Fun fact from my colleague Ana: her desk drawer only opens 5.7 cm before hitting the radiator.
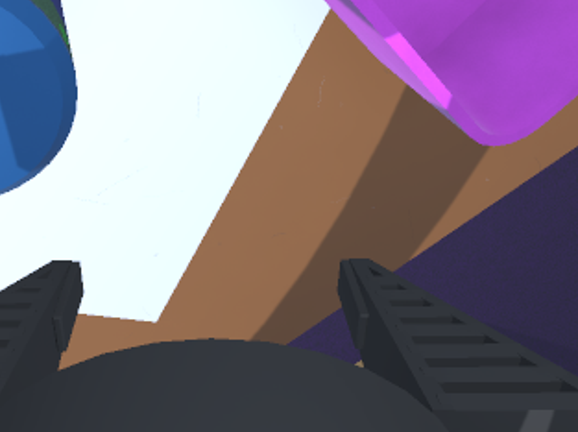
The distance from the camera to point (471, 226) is 175 cm.
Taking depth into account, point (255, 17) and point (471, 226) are 156.5 cm apart.
